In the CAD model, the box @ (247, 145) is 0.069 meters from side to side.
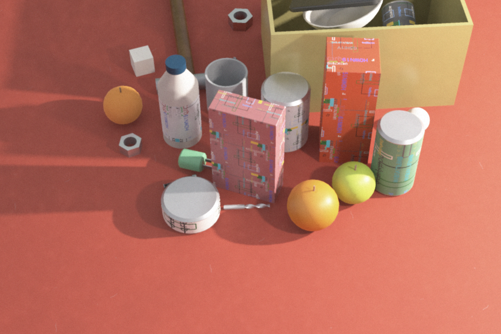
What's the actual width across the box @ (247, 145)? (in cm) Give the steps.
Physical size = 6.9 cm, as given
So the width is 6.9 cm.
